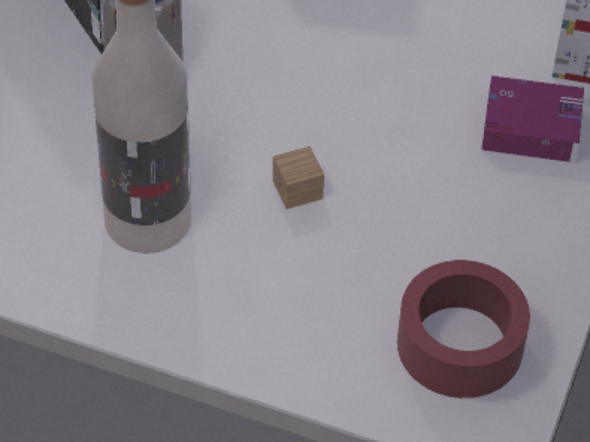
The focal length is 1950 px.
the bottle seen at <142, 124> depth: 1.5 metres
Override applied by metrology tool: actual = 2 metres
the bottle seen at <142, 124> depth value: 2 metres
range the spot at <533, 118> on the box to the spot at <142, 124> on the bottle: 0.5 metres
